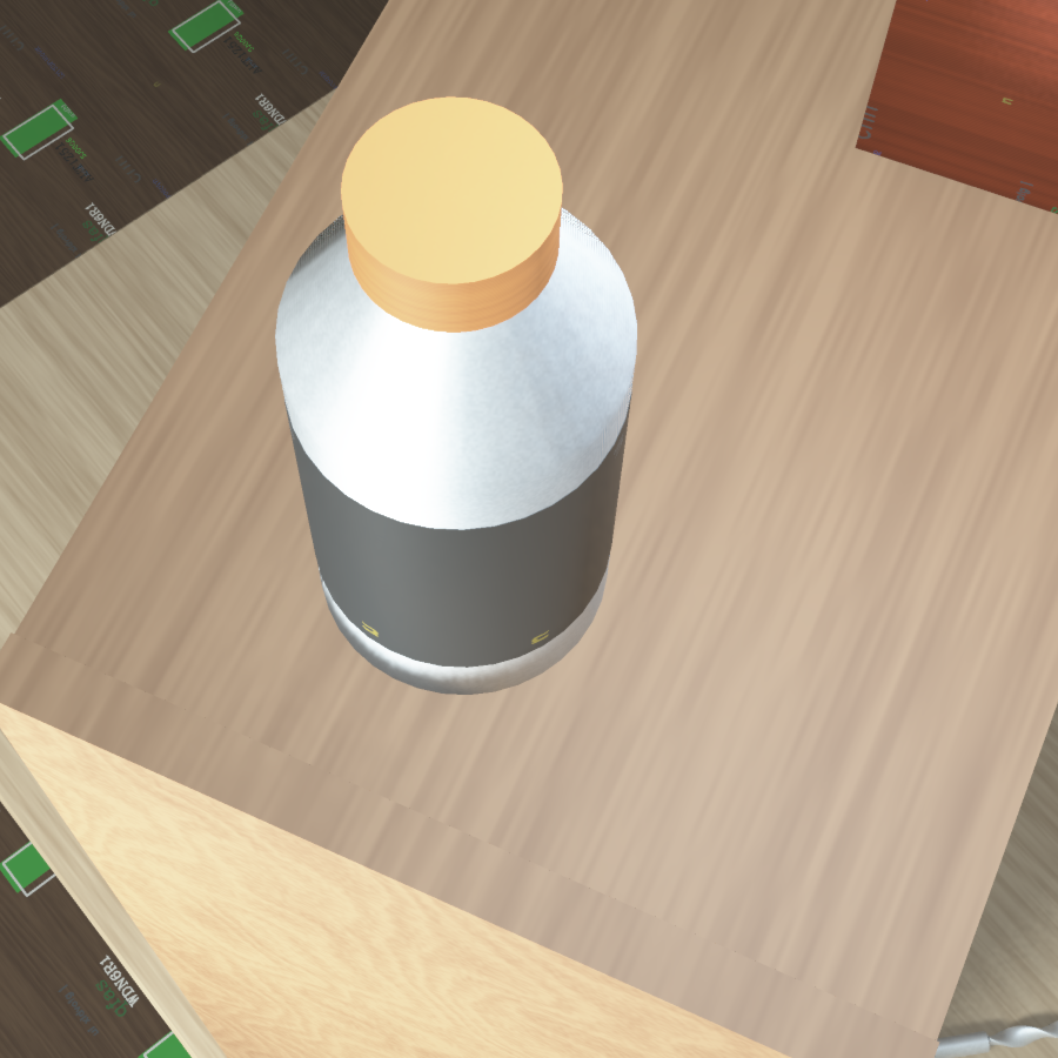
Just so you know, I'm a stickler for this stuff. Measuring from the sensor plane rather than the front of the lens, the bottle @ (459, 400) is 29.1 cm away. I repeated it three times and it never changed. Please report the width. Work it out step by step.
Distance from the camera ≈ 29.1 cm (your figure)
Endpoints: (280, 376), (628, 414)
Size in pixels = √((628 - 280)² + (414 - 376)²) = 350 px
Focal length ≈ 2030 px
Actual size = distance from the camera × size in pixels / focal length = 29.1 × 350 / 2030 = 5.0 cm
